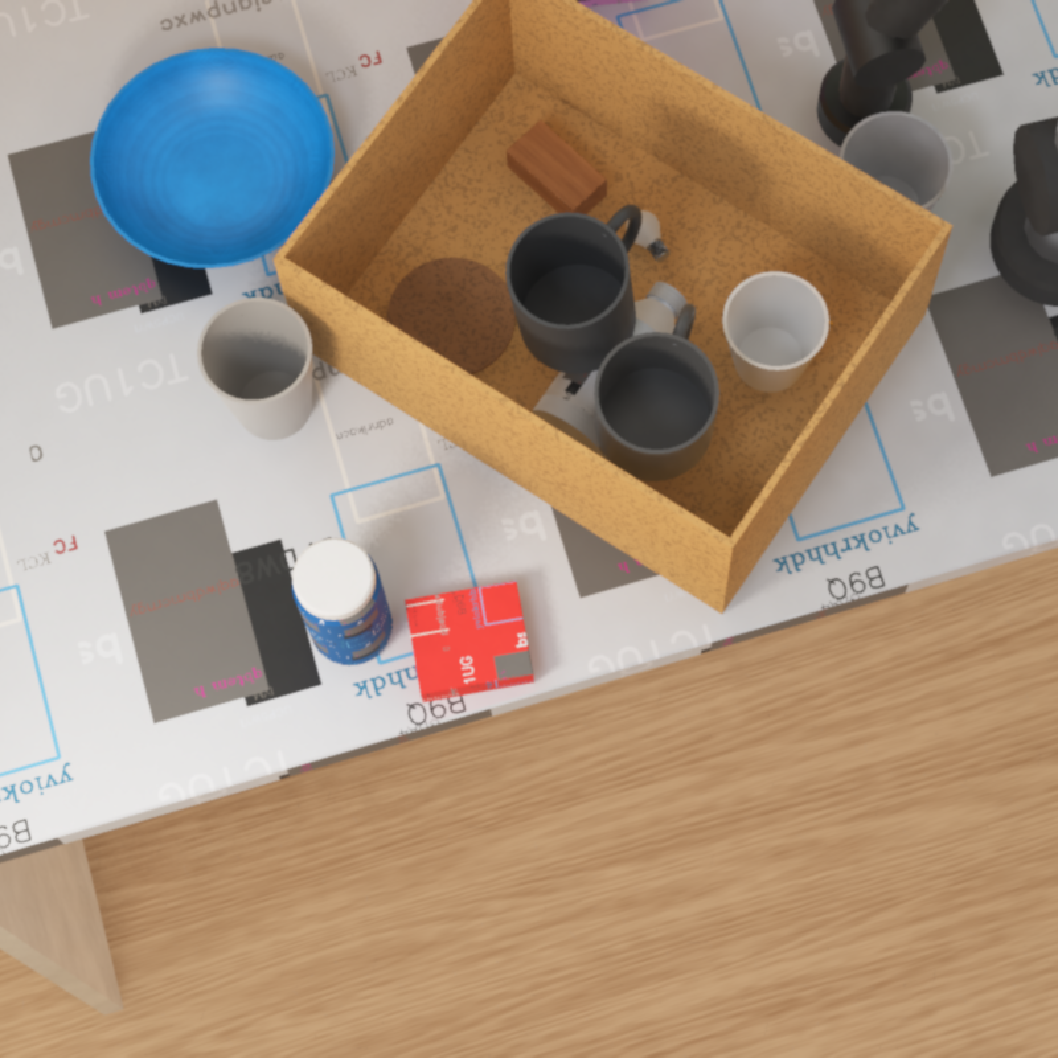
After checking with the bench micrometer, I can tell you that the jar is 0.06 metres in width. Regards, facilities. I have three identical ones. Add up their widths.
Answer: That would be 0.18 metres.
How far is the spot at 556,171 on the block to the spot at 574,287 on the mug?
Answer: I get 0.13 metres.
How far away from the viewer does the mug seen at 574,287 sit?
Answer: Depth: 1.87 metres.
